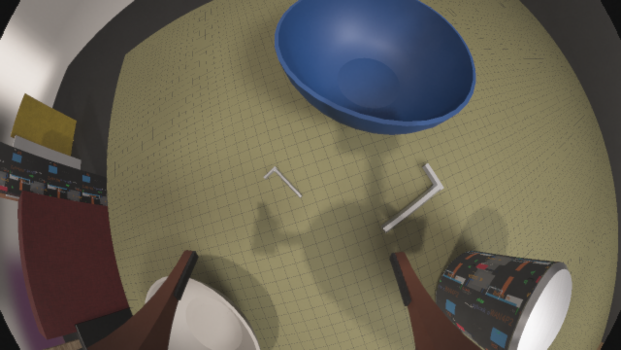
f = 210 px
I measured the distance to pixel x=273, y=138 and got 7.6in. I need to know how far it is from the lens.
7.6in
